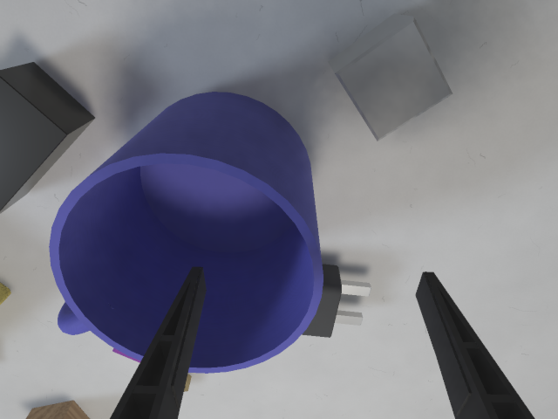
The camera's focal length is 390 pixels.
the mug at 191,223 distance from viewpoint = 206 mm
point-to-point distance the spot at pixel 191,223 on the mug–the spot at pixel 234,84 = 76 mm
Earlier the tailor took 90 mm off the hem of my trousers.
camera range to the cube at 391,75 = 141 mm
